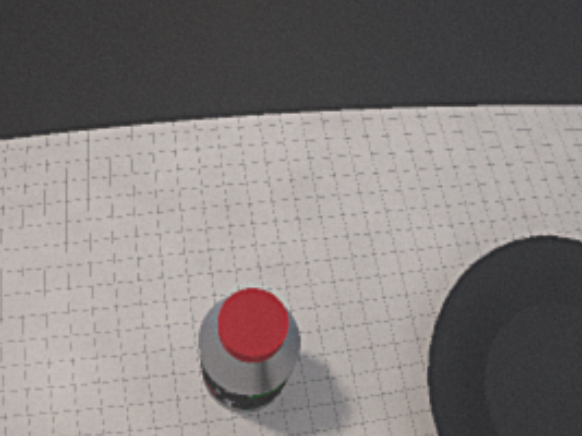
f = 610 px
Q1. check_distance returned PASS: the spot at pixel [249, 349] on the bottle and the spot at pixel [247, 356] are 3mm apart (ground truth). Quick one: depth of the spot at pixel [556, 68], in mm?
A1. Roughly 1363mm.

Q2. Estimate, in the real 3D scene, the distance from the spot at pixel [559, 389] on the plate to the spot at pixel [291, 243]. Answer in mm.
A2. Roughly 202mm.

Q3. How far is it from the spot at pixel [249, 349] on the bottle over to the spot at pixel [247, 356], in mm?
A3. 3mm.

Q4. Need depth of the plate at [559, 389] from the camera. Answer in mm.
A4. Roughly 363mm.

